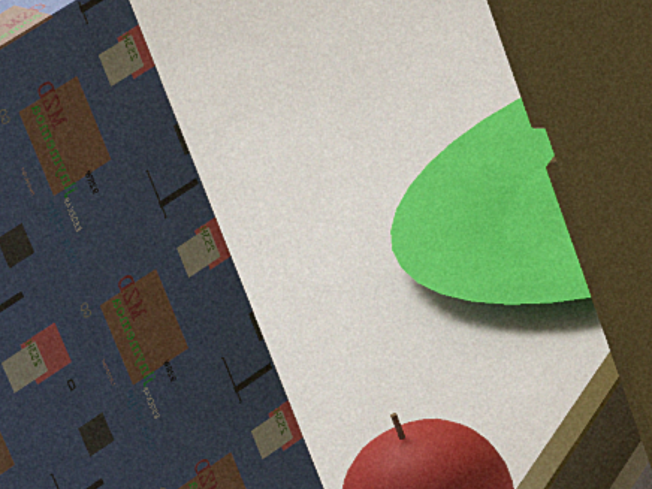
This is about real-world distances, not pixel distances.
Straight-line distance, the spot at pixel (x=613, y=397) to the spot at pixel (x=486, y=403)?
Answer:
0.31 metres
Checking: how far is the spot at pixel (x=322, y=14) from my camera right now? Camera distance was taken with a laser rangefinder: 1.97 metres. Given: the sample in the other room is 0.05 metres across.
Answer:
1.97 metres
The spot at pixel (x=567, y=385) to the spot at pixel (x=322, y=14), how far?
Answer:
0.45 metres
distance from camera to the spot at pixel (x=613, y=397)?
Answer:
1.26 metres
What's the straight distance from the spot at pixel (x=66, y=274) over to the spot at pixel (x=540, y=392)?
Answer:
0.35 metres
